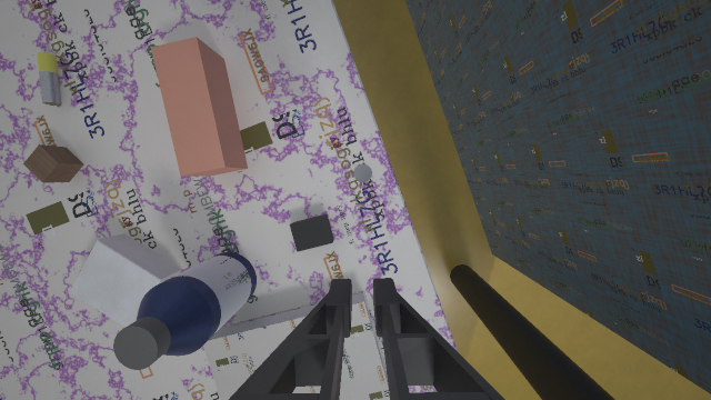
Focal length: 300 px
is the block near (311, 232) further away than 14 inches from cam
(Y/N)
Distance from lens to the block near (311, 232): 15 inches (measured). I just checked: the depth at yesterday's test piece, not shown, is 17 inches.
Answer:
Y
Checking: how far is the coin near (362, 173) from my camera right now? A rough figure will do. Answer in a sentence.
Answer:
Seen from the camera, the coin near (362, 173) lies at a depth of 15 inches.
